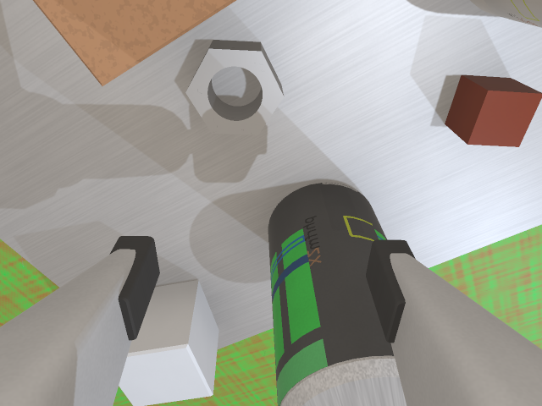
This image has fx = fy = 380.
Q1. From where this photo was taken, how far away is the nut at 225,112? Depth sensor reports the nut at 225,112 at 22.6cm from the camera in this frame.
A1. It's 22.6cm.

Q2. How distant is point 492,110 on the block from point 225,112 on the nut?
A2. Straight line: 15.2cm.

